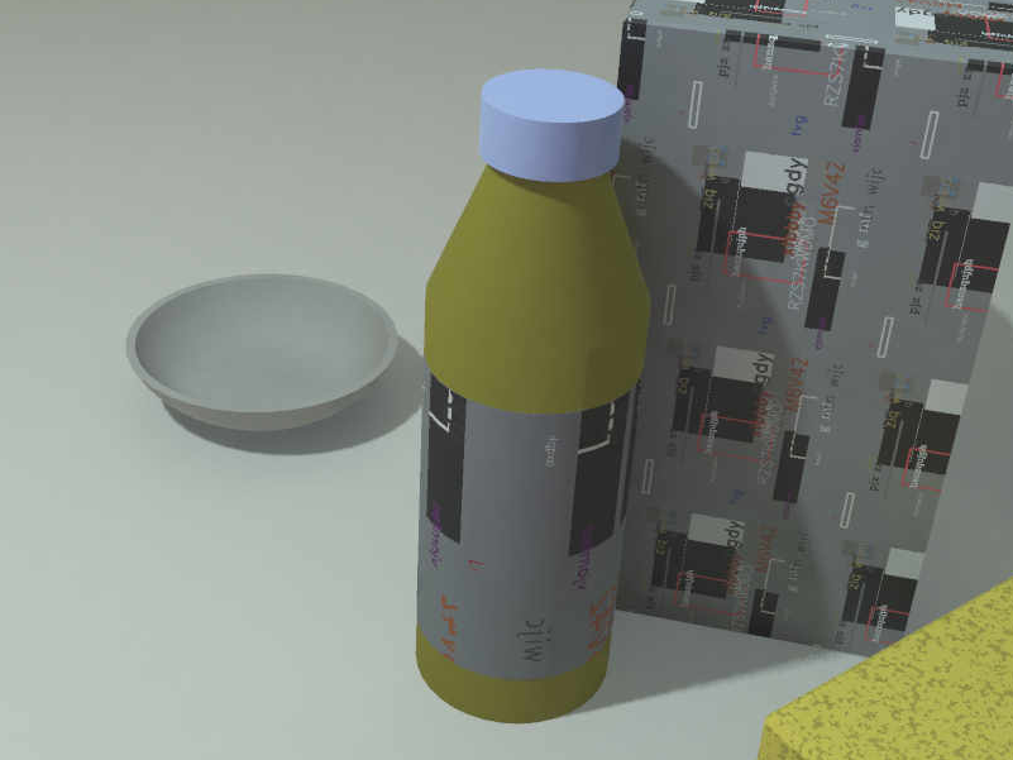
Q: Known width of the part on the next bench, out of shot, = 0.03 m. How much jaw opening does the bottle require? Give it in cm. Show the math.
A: Distance from the camera ≈ 33.7 cm
Endpoints: (423, 392), (639, 400)
Size in the image = √((639 − 423)² + (400 − 392)²) = 216 px
Focal length ≈ 1490 px
Real size = distance from the camera × size in the image ÷ focal length = 33.7 × 216 ÷ 1490 = 4.9 cm
